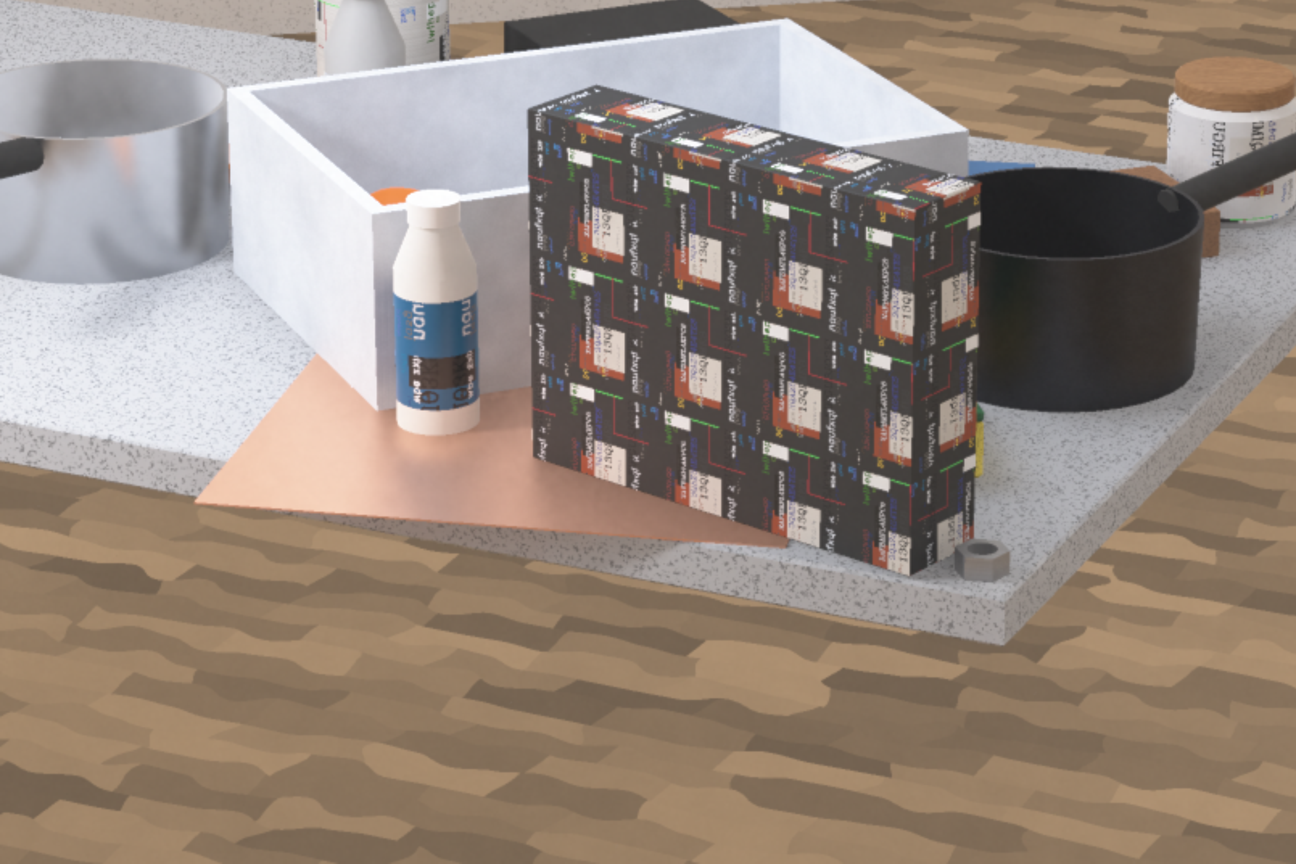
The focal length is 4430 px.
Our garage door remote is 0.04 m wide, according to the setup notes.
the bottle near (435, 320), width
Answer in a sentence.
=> In reality, the bottle near (435, 320) is 0.05 m wide.
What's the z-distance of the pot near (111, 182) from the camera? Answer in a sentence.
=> The pot near (111, 182) has a depth from the camera of 2.72 m.
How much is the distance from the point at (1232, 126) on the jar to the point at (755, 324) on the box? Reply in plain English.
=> Straight-line distance, the point at (1232, 126) on the jar to the point at (755, 324) on the box: 0.58 m.
